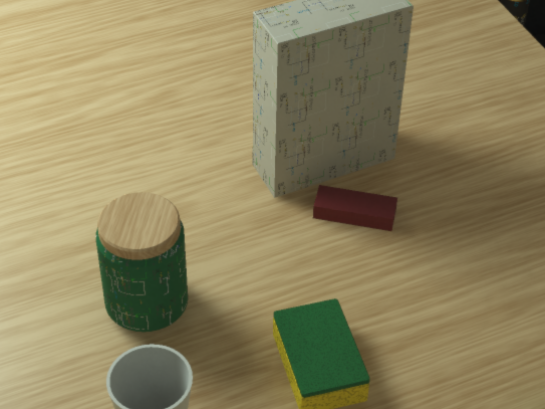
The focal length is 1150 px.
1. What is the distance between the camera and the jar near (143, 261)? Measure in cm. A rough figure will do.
Roughly 111 centimetres.
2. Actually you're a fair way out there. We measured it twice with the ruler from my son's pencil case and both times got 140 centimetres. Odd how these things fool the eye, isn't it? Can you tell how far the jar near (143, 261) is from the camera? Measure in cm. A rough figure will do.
140 centimetres.
